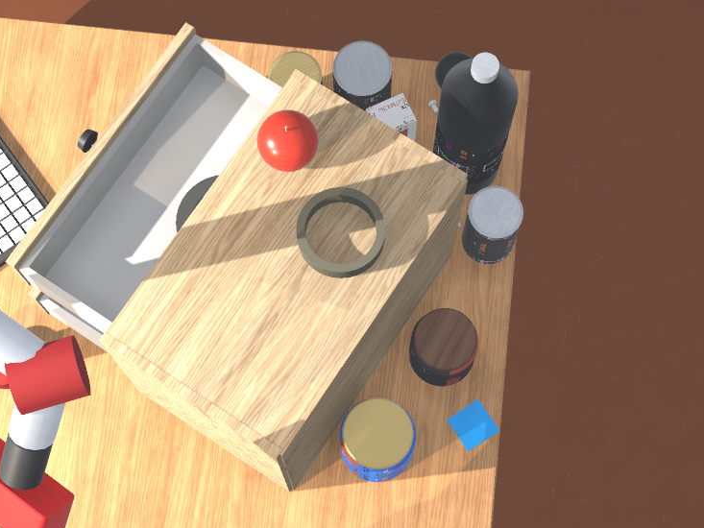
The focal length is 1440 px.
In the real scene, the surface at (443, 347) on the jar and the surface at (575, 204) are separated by 3.8 feet, point to point.
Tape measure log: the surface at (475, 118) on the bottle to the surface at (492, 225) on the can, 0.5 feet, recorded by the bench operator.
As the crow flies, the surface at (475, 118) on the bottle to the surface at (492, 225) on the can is 0.5 feet.
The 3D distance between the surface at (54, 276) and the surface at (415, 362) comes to 1.4 feet.
